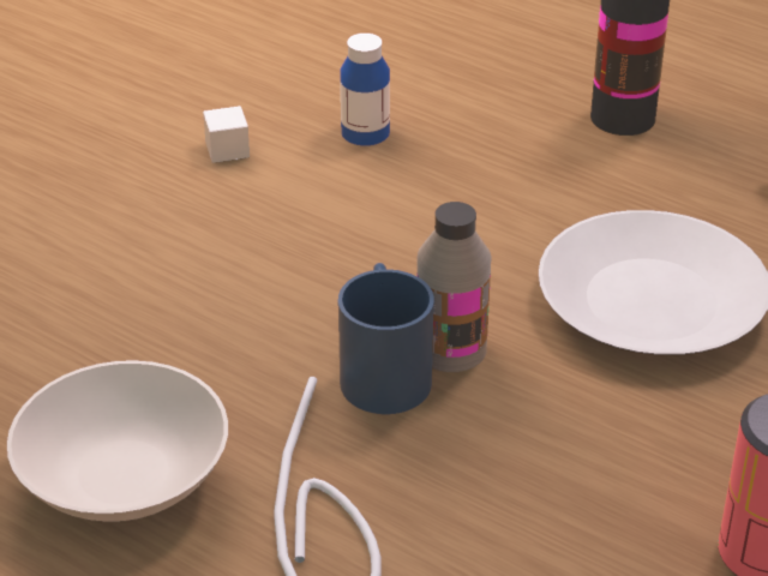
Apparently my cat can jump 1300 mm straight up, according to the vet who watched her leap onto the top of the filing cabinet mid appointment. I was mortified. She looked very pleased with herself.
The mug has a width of 68 mm.
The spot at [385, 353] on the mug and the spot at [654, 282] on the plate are 270 mm apart.
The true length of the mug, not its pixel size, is 108 mm.
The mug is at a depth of 1197 mm.
